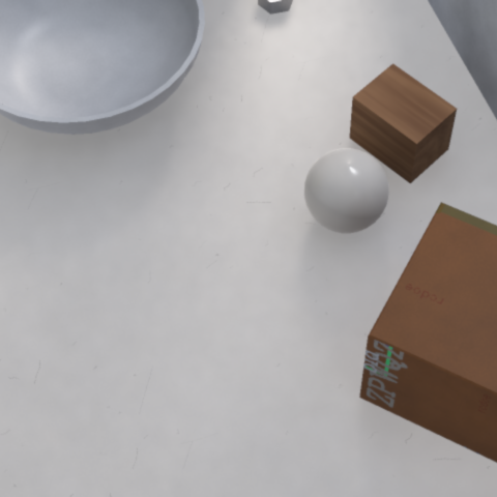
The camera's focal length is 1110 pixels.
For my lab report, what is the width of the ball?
0.041 m
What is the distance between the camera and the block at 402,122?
0.564 m
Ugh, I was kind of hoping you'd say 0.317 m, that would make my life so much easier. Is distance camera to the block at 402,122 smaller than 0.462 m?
Nope
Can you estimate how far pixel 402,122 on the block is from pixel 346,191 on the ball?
0.054 m
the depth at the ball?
0.537 m
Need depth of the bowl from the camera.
0.626 m
